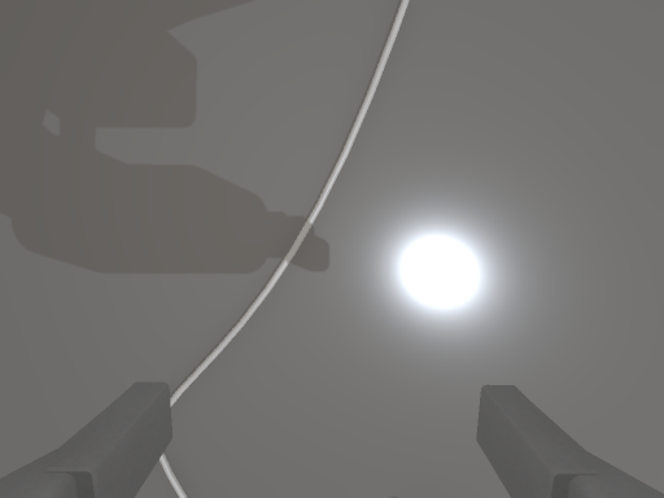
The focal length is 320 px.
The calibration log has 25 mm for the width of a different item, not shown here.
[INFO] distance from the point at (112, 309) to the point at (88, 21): 166 mm
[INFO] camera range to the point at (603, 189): 202 mm
